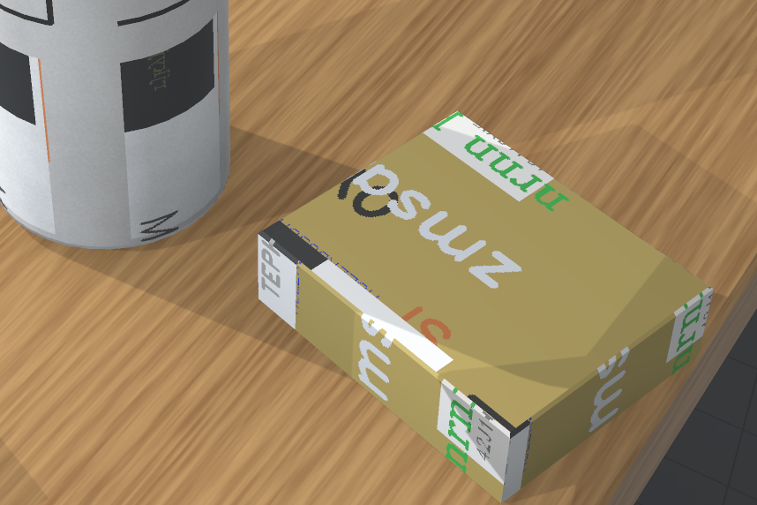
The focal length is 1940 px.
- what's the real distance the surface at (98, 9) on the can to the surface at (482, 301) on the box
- about 115 millimetres
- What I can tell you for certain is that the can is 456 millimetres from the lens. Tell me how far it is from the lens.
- 456 millimetres
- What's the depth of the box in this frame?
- about 464 millimetres
